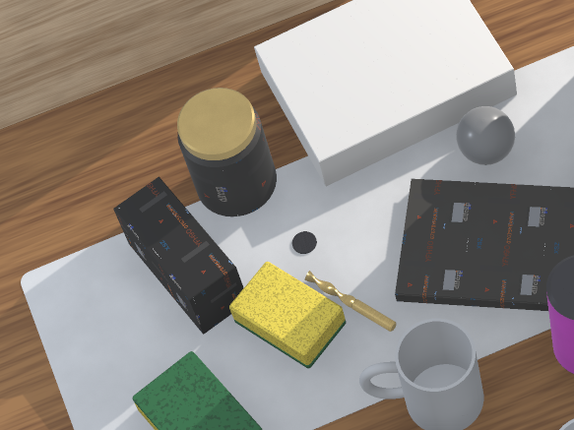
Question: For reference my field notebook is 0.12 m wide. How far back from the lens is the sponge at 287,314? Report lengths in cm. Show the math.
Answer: Actual size ≈ 6.4 cm
Endpoints: (268, 343), (305, 285)
Apparent size = √((305 - 268)² + (343 - 285)²) = 69 px
Focal length ≈ 2240 px
Distance = focal length × actual size / apparent size = 2240 × 6.4 / 69 = 207.8 cm
